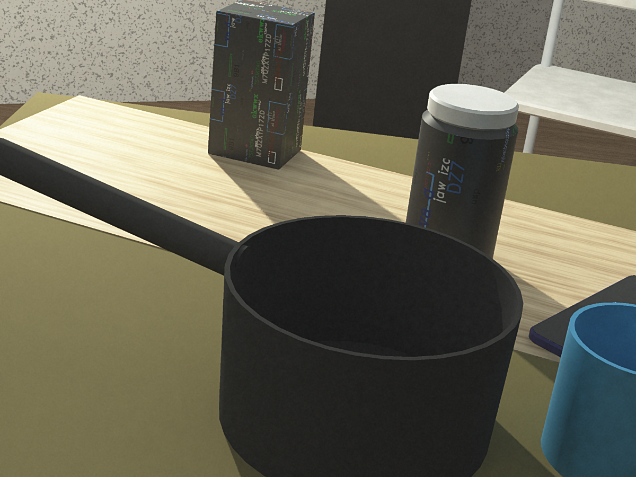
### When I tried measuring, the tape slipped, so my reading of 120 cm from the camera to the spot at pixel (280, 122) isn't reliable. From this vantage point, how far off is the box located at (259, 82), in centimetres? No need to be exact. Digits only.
94

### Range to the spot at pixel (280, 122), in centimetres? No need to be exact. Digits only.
94

